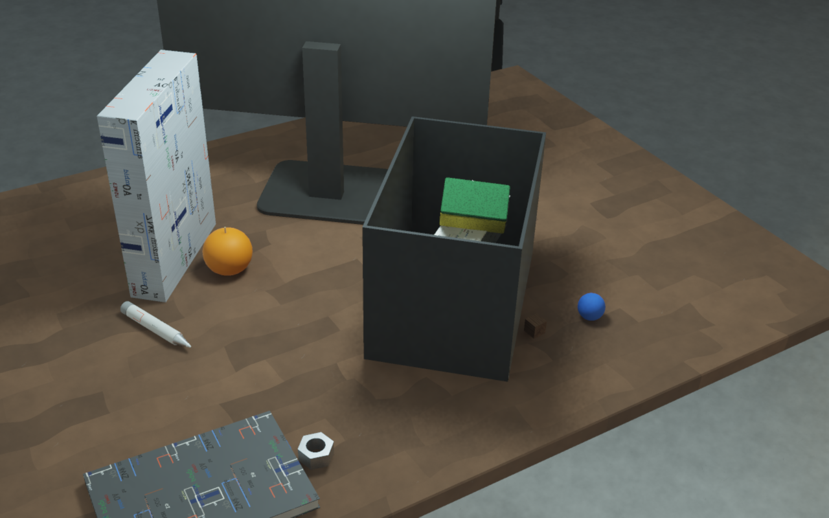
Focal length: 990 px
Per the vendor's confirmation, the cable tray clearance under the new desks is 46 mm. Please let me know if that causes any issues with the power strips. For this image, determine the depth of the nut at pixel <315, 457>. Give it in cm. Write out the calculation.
Actual size ~ 4.3 cm
Endpoints: (298, 454), (333, 447)
Apparent size = sqrt((333 - 298)**2 + (454 - 447)**2) = 36 px
Distance from the camera = focal length * actual size / apparent size = 990 * 4.3 / 36 = 118.2 cm
